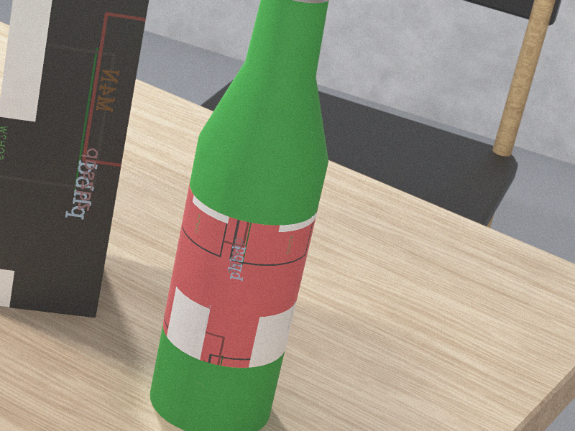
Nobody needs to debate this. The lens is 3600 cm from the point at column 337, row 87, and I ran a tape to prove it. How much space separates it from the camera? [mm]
3600 cm can't be right. It looks like about 3642 mm.
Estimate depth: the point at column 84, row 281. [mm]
797 mm
